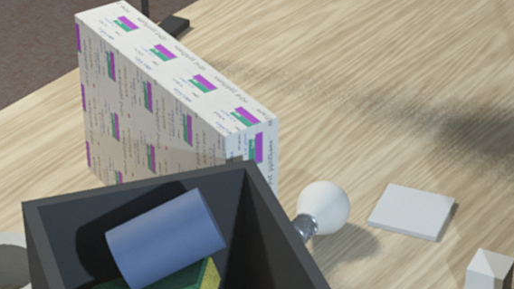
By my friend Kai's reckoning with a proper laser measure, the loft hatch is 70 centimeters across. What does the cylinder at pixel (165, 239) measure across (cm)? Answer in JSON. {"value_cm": 5.3}
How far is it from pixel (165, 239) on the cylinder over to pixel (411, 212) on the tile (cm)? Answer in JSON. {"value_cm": 38.8}
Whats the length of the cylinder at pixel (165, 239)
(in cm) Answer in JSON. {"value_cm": 8.4}
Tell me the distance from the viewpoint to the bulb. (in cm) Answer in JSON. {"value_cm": 132.1}
